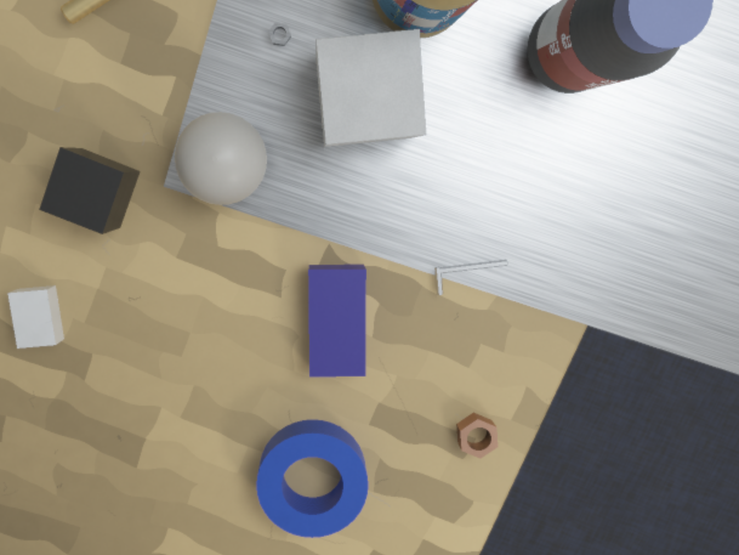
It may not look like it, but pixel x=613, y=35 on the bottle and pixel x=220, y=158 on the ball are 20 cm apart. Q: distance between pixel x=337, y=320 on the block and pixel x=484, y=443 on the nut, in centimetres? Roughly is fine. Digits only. 13
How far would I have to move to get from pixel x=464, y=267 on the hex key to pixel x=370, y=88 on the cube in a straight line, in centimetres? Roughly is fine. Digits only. 13
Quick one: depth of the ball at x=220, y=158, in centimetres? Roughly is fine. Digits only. 36
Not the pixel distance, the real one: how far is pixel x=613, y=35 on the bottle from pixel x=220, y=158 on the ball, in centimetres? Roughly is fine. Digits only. 20
